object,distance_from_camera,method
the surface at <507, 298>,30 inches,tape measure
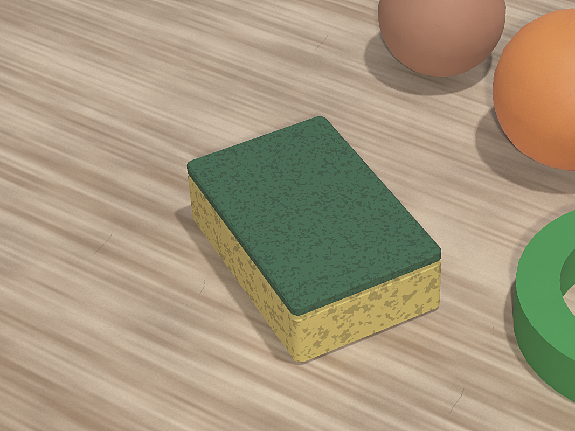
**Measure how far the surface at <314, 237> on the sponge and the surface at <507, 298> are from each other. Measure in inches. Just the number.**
4

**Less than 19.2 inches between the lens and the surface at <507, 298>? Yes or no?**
No.

